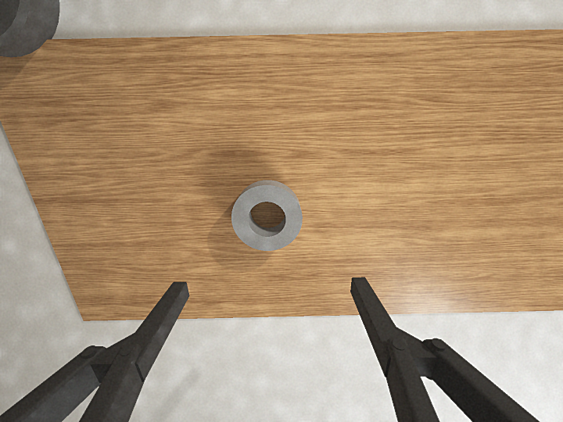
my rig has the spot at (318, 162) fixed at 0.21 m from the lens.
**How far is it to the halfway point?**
0.105 m

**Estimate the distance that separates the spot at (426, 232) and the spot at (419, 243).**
0.014 m

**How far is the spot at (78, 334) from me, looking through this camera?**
0.284 m

